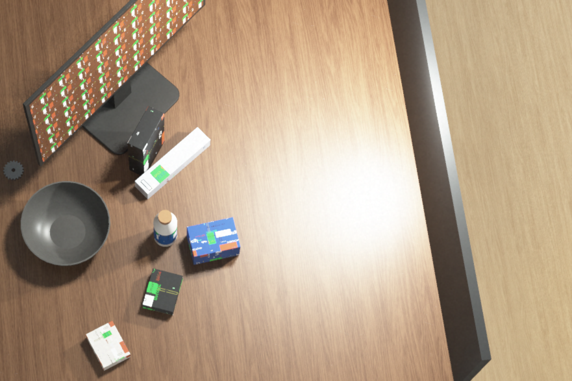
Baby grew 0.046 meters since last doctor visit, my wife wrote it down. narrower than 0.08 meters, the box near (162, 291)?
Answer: Yes
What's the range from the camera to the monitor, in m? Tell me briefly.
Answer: Estimated at 3.03 meters.
